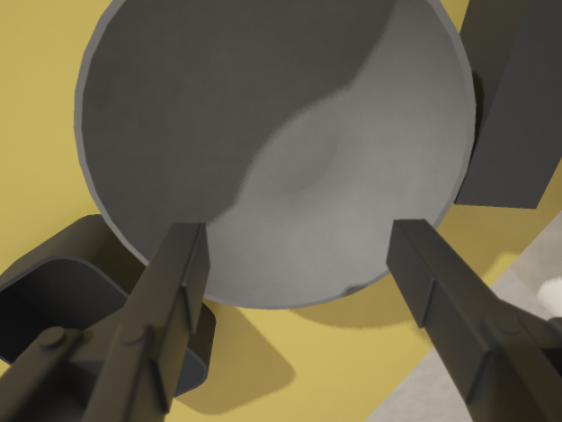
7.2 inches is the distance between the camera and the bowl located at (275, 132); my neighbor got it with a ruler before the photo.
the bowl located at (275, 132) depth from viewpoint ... 7.2 inches
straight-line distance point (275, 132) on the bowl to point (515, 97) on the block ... 4.2 inches
